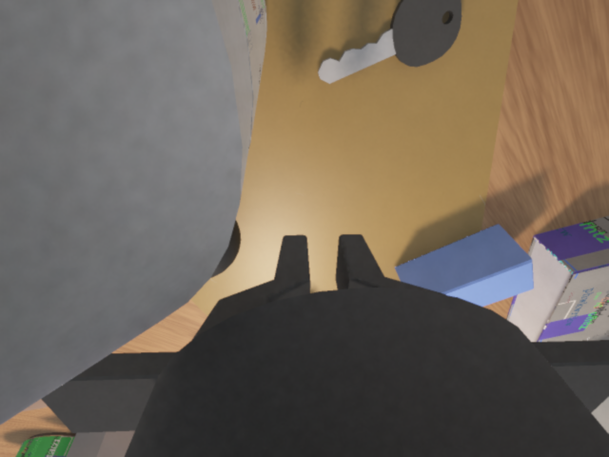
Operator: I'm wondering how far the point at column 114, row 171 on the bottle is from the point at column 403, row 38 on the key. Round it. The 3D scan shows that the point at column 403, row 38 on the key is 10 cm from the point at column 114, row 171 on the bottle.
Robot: 10 cm.
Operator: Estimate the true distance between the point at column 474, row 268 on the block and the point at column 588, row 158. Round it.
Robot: 7 cm.
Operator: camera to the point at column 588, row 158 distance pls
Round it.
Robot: 12 cm.
